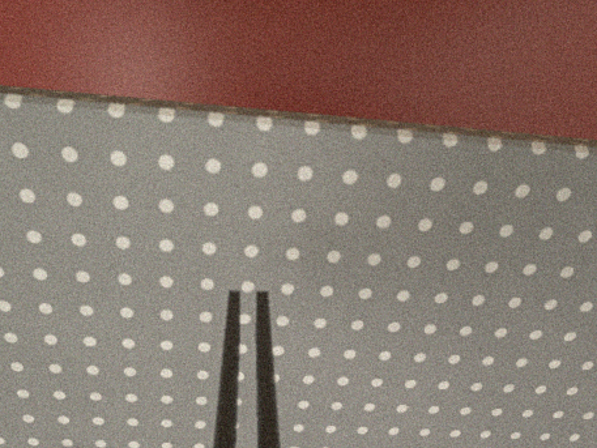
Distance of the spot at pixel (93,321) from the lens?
The scene depth at the spot at pixel (93,321) is 134mm.
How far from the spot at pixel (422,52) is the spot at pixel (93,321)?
In the real scene, the spot at pixel (93,321) and the spot at pixel (422,52) are separated by 986mm, point to point.
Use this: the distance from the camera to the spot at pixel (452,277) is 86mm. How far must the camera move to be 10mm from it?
It works out to 76mm.
